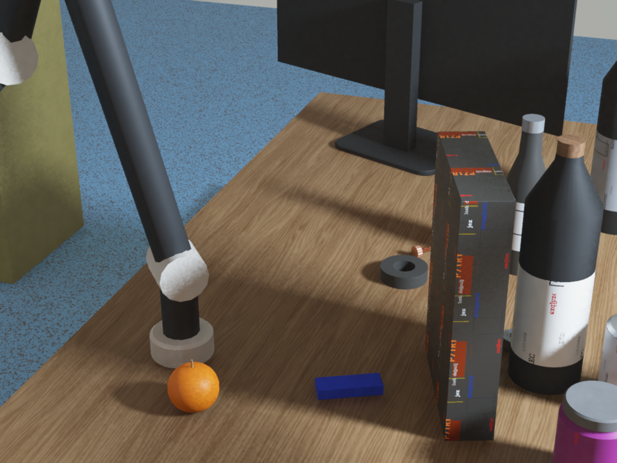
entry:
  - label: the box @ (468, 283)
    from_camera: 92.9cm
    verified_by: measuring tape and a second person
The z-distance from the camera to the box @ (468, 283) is 92.9cm.
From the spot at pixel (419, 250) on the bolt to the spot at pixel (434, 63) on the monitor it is 35.5cm.
